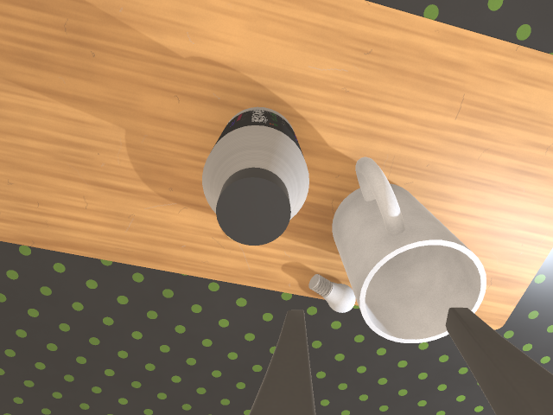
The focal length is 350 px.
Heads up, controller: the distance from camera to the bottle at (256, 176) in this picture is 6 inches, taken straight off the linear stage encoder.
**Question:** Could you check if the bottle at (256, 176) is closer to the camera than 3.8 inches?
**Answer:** no

